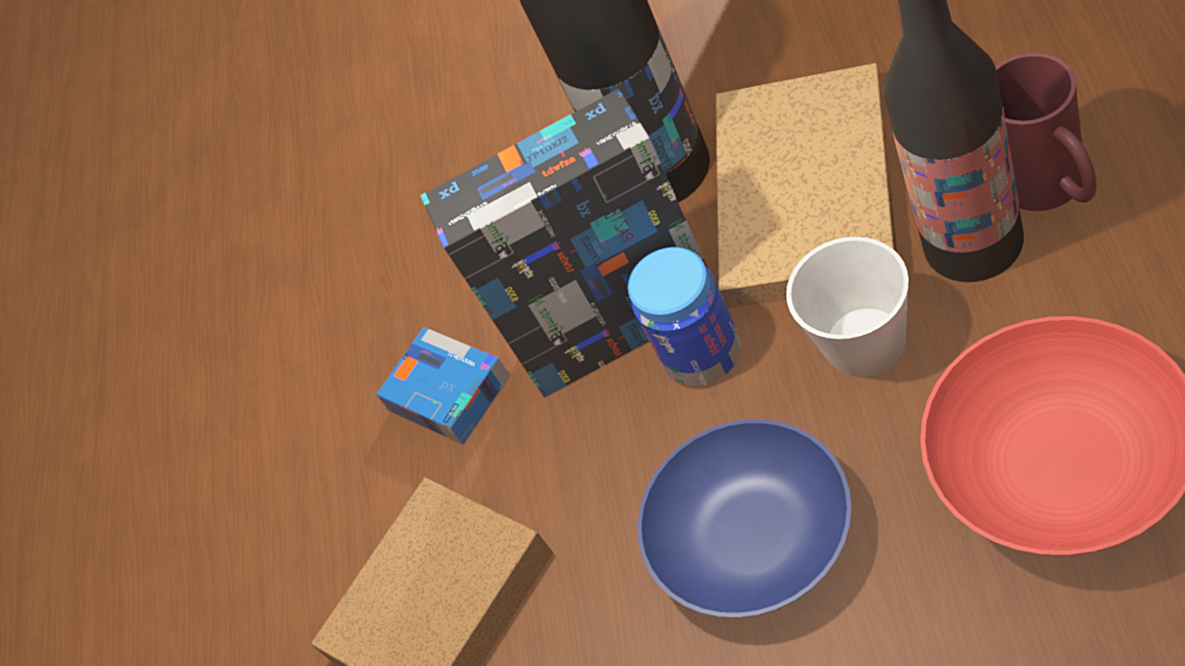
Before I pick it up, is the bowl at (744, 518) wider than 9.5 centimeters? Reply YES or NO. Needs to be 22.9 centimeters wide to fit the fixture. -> YES
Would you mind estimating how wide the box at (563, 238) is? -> 16.1 centimeters
